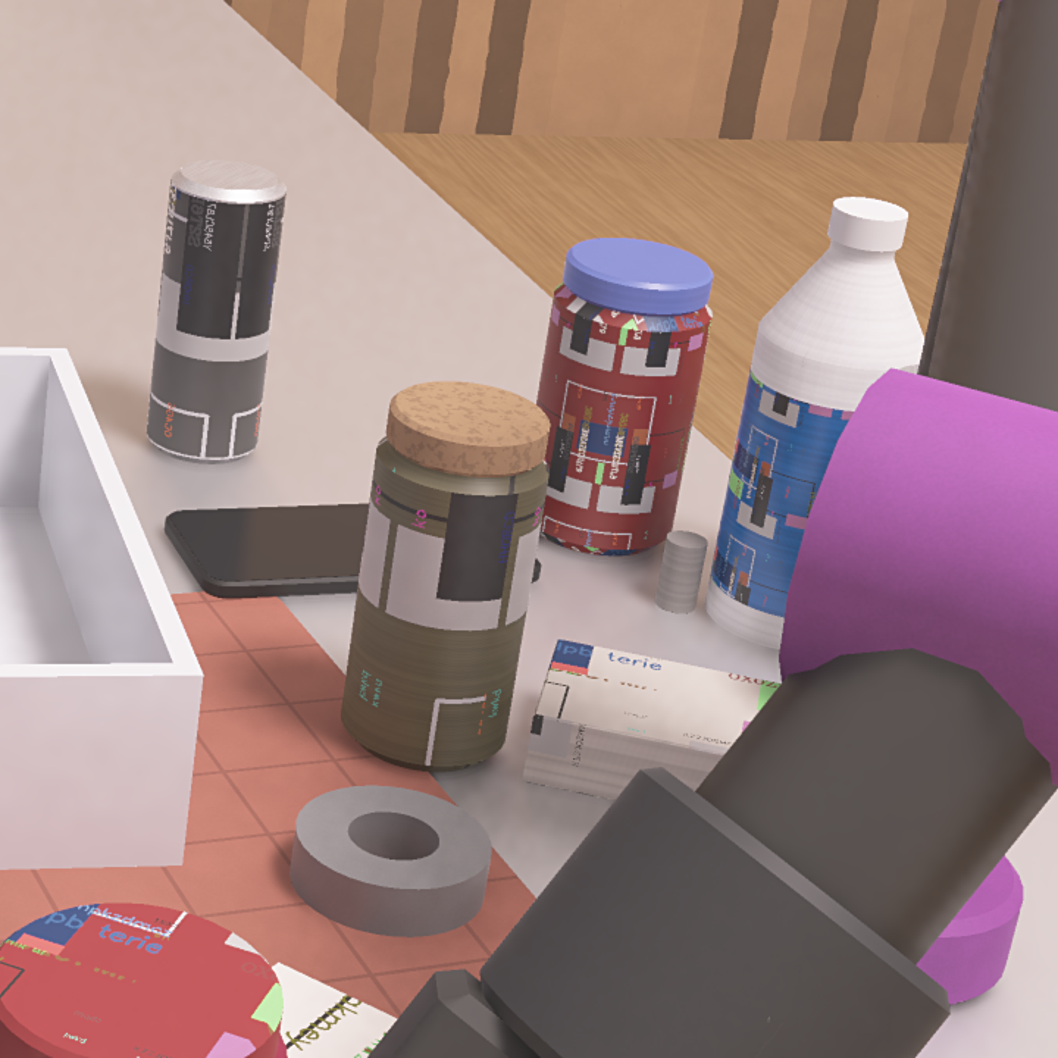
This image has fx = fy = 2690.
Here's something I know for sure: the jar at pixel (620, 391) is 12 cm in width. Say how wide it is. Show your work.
Actual span = 12.0 cm (your figure)
There's nothing to calculate: the width is 12.0 cm.
